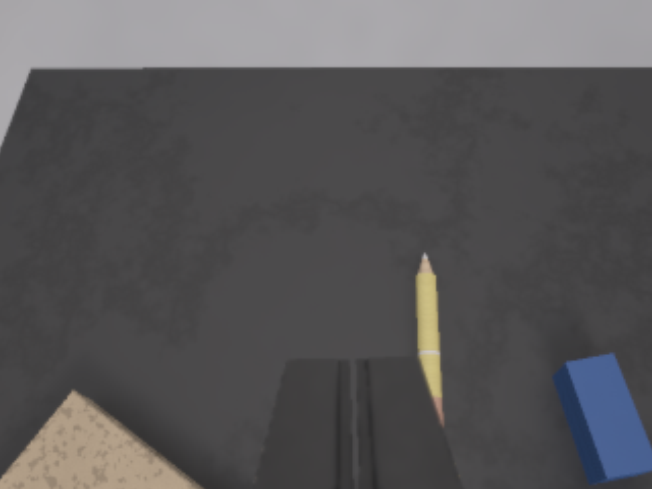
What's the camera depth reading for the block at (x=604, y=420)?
roughly 26.1 cm
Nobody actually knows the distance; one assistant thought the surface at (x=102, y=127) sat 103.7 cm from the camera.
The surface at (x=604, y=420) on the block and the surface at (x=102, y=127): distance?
roughly 30.4 cm
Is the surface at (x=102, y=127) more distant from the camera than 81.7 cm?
no
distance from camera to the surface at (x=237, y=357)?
roughly 31 cm
